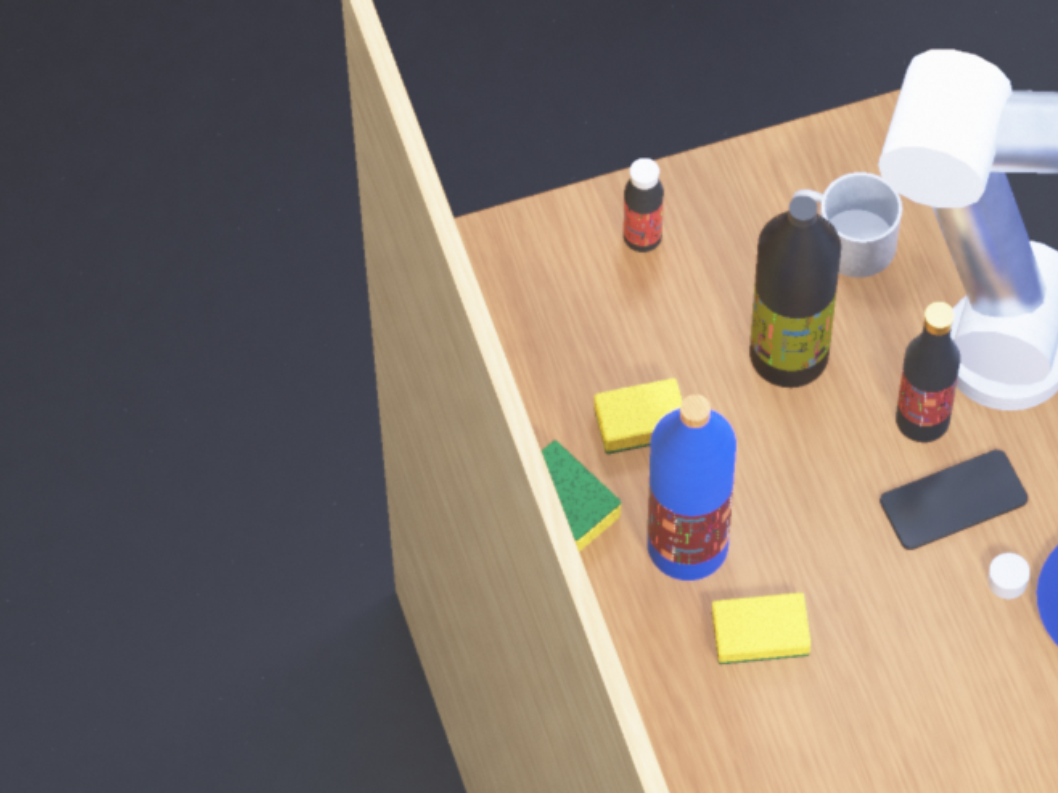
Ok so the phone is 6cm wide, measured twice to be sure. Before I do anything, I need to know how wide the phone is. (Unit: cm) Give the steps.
True size ≈ 6.0 cm (given)
So the width is 6.0 cm.
